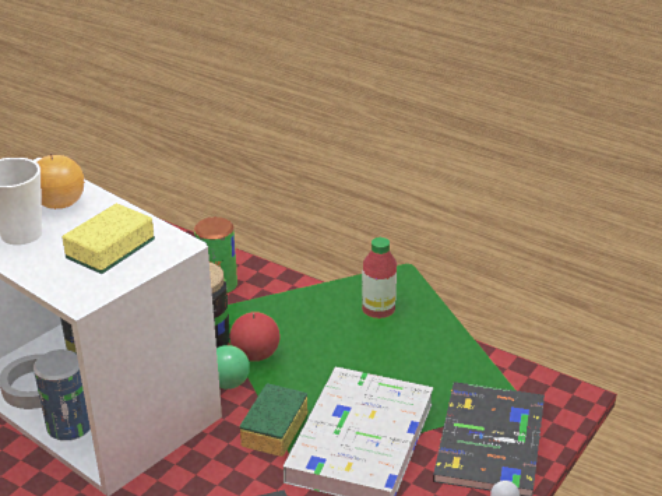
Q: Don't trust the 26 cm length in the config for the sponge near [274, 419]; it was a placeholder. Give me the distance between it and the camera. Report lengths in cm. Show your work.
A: Actual size ≈ 10.8 cm
Endpoints: (256, 449), (291, 388)
Size in the image = √((291 − 256)² + (449 − 388)²) = 70 px
Focal length ≈ 1110 px
Depth = focal length × actual size ÷ size in the image = 1110 × 10.8 ÷ 70 = 171.3 cm
